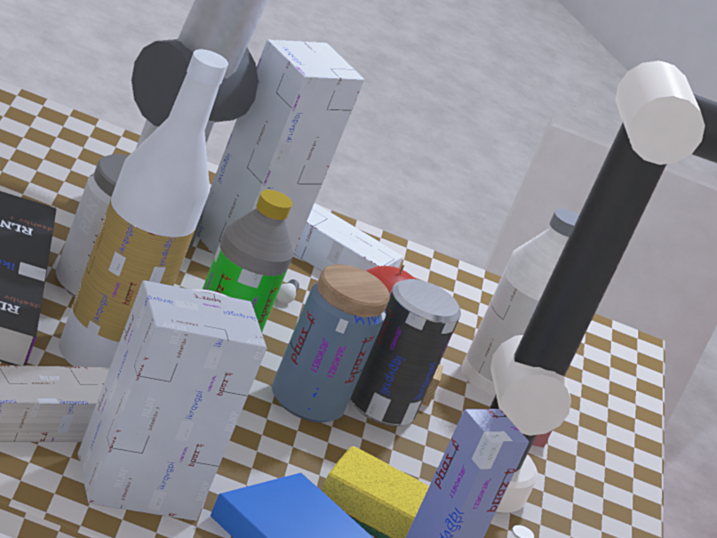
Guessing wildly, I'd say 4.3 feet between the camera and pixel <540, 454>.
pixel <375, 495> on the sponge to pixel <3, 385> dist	1.1 feet.
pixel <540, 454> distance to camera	7.5 feet.
